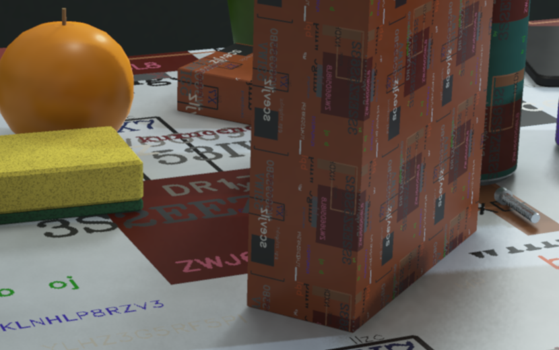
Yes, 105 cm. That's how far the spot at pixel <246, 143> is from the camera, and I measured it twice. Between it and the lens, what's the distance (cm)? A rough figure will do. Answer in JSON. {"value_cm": 105}
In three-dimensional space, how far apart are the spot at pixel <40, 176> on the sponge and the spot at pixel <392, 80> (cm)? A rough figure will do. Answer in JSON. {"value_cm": 23}
